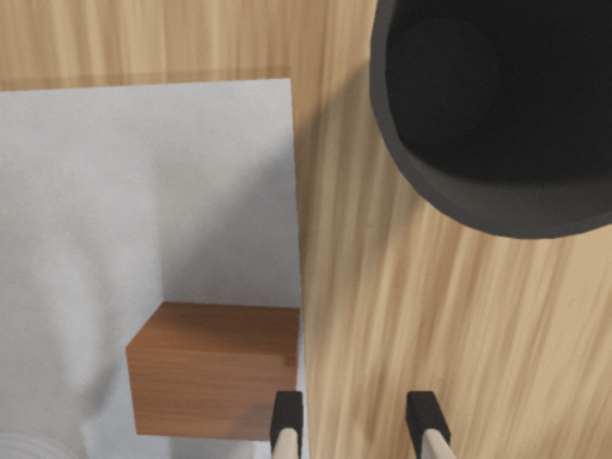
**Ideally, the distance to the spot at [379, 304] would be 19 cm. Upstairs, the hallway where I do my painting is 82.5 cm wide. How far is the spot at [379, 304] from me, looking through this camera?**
17.4 cm

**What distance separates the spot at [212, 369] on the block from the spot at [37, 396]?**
12.3 cm

